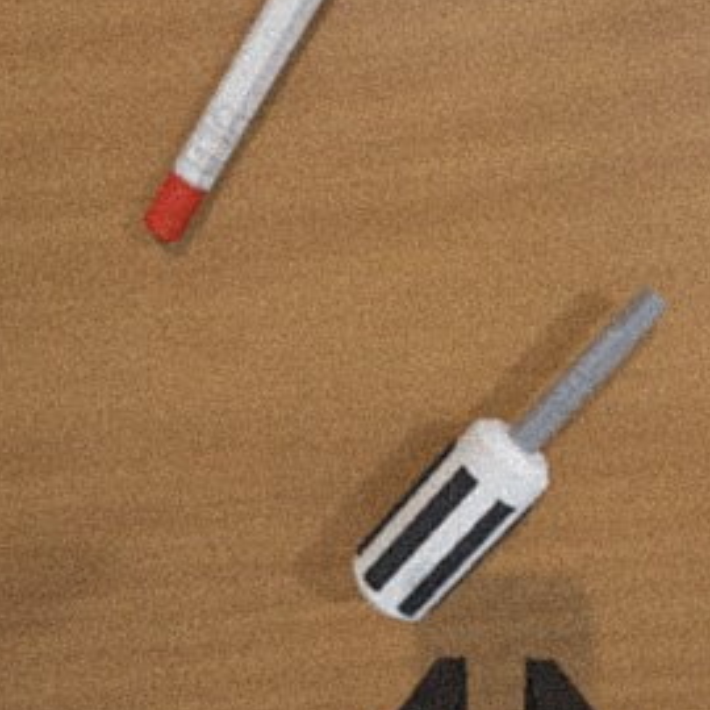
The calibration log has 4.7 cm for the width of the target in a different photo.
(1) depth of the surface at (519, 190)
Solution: 15.8 cm
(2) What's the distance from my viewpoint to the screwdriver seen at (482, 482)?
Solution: 15.3 cm
